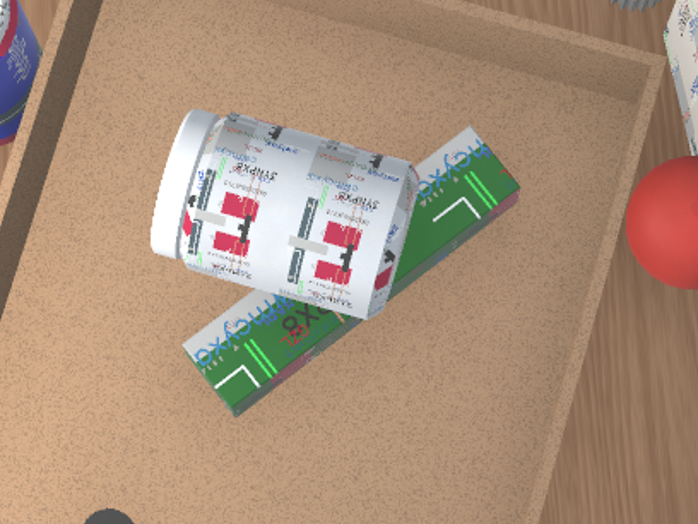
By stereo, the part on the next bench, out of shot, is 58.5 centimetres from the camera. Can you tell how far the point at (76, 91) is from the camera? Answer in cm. About 129.9 centimetres
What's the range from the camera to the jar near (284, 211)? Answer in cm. About 116.4 centimetres
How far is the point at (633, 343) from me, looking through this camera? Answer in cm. About 127.1 centimetres
